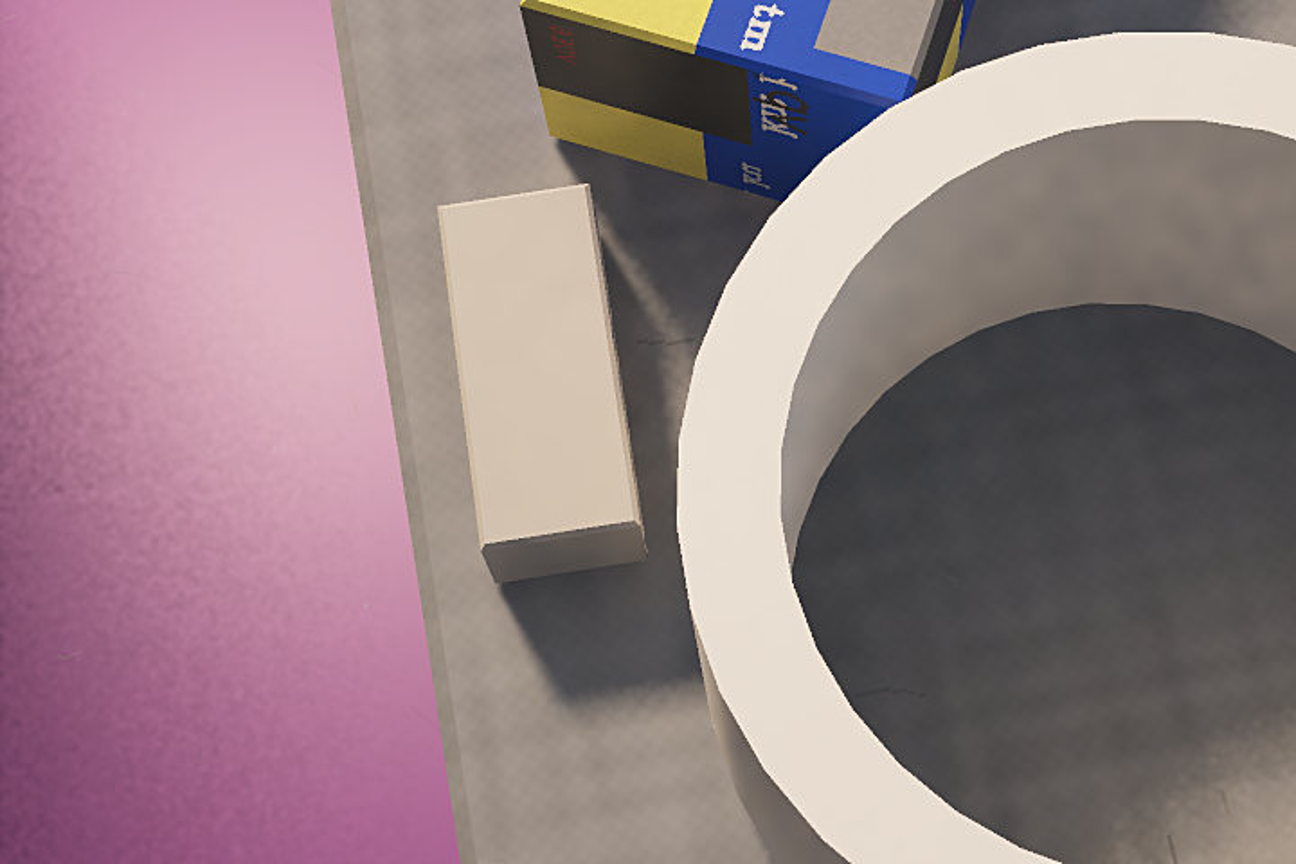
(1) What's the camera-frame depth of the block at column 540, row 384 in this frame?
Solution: 28.1 centimetres
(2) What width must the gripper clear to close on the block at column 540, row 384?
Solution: 1.8 centimetres
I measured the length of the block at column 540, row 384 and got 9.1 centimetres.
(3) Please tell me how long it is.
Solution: 9.1 centimetres
